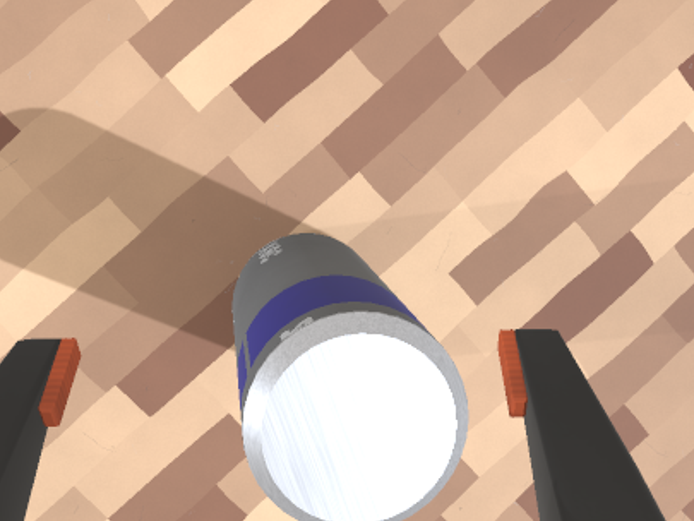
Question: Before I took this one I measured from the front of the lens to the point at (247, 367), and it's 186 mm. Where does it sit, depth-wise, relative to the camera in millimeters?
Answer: 186 mm from the camera.

